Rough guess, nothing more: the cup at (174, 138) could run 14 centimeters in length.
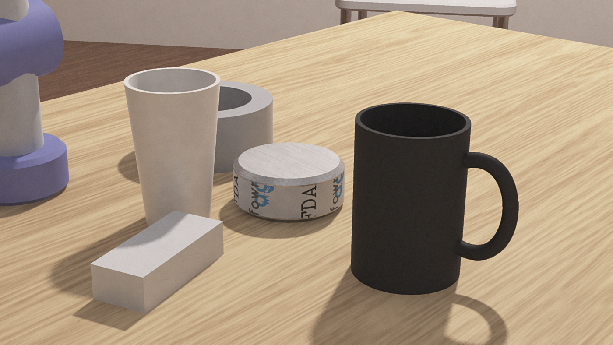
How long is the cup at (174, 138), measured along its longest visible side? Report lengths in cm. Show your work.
Depth ≈ 68.2 cm
Endpoints: (170, 67), (189, 213)
Size in pixels = √((189 - 170)² + (213 - 67)²) = 147 px
Focal length ≈ 950 px
Actual size = depth · size in pixels / focal length = 68.2 · 147 / 950 = 10.6 cm
